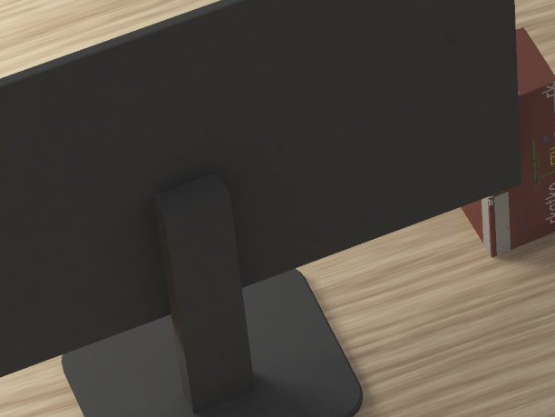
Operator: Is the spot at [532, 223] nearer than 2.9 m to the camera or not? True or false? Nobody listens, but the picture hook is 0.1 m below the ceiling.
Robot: false
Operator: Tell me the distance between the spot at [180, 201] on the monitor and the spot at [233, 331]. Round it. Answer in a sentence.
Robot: It comes to 0.2 m.
